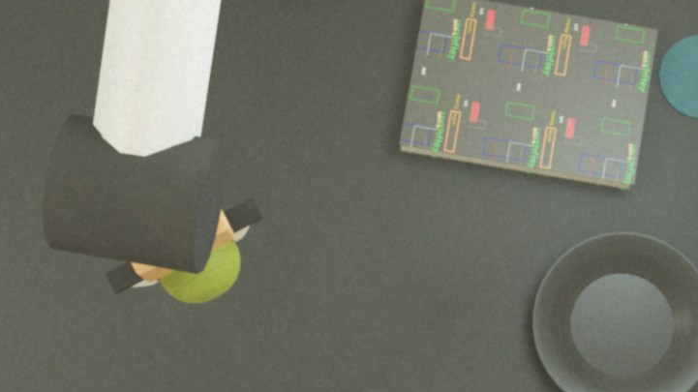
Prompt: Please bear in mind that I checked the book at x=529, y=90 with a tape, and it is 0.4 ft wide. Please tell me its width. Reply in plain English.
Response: Using the given value, 0.4 ft.

